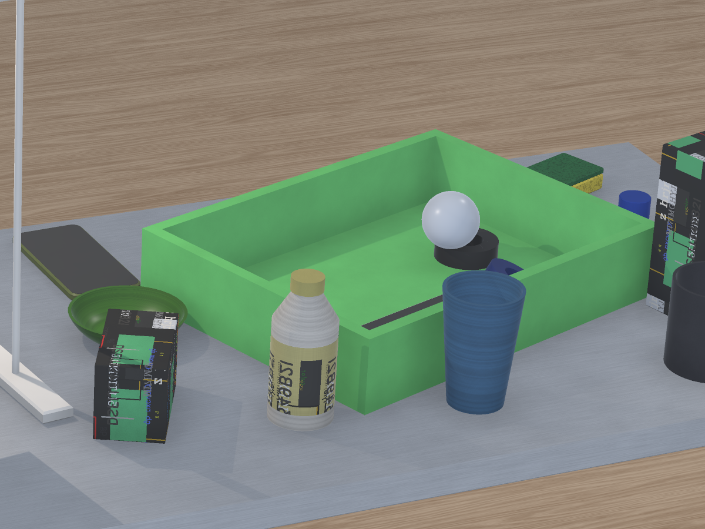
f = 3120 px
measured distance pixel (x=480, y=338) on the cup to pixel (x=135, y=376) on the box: 1ft.
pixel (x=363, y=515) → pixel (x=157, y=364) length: 4.4ft.
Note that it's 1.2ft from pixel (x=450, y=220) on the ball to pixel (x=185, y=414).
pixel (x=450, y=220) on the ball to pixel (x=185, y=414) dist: 1.2ft.
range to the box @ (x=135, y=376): 8.1ft.
